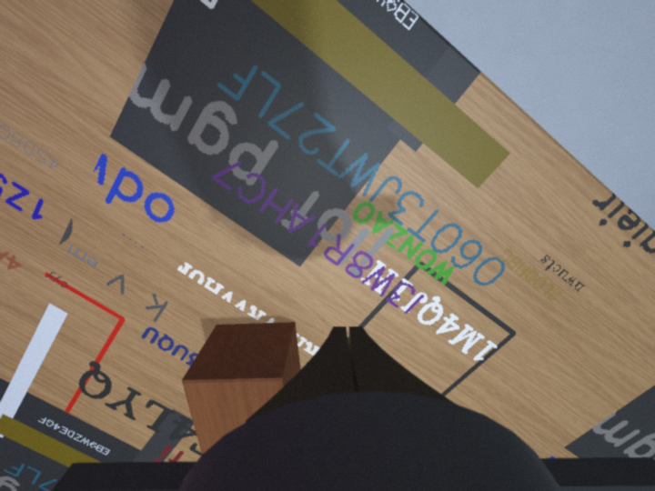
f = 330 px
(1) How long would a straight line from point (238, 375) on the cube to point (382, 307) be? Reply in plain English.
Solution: Straight-line distance, point (238, 375) on the cube to point (382, 307): 10 cm.
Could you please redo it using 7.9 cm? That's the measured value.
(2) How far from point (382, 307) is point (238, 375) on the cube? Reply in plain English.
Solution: Measured point to point, point (238, 375) on the cube and point (382, 307) are 7.9 cm apart.
